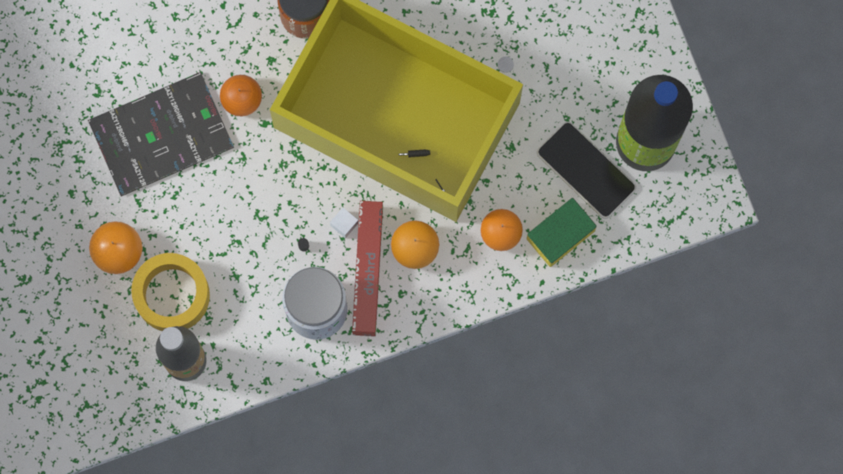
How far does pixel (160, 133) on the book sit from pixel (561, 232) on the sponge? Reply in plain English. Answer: The straight-line distance between pixel (561, 232) on the sponge and pixel (160, 133) on the book is 60 centimeters.
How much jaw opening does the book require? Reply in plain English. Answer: Measured across, the book comes to 12 centimeters.
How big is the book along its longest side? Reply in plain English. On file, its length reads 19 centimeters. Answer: The true length of the book, not its pixel size, is 19 centimeters.
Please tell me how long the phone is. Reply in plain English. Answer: The longest visible dimension of the phone is 15 centimeters.
